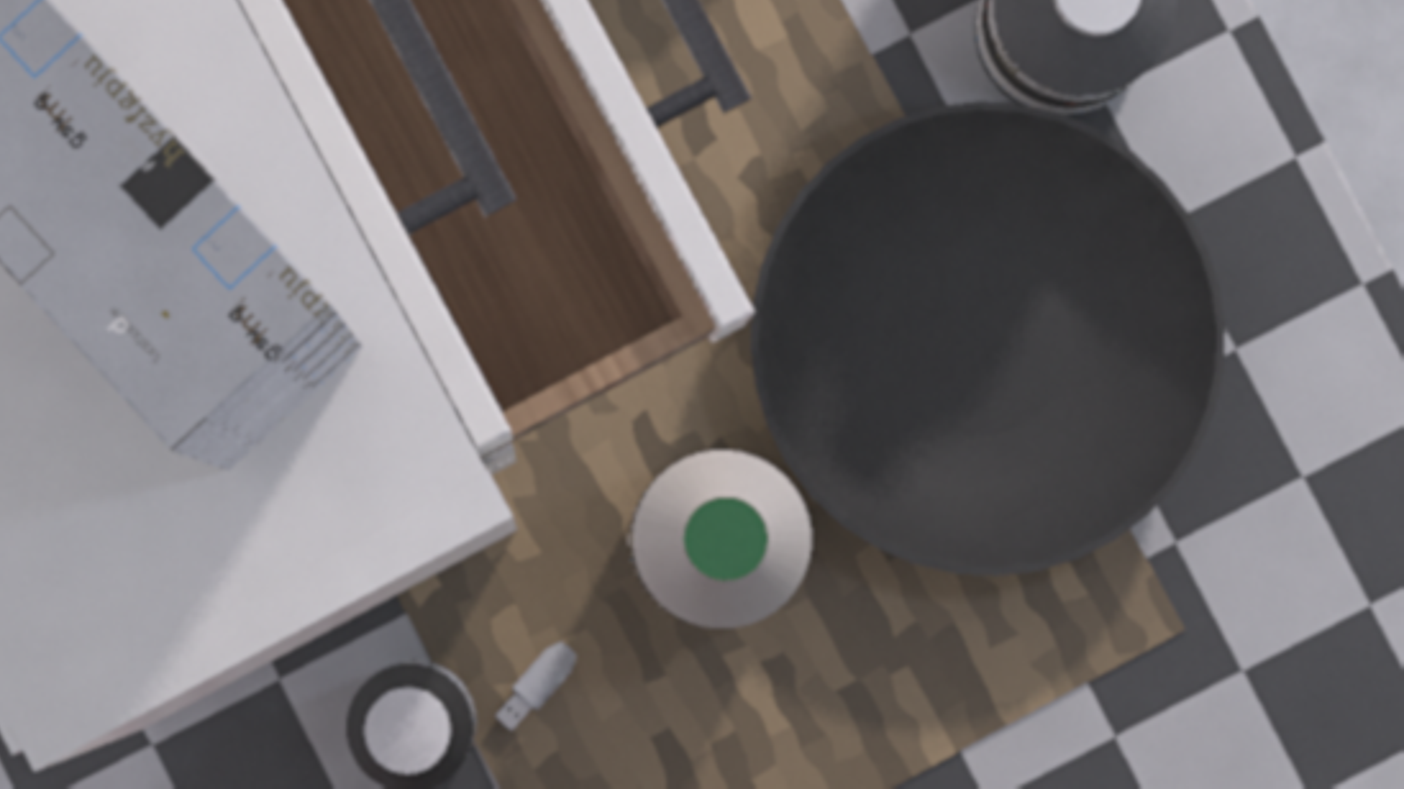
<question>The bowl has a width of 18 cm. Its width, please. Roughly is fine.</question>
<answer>18 cm</answer>
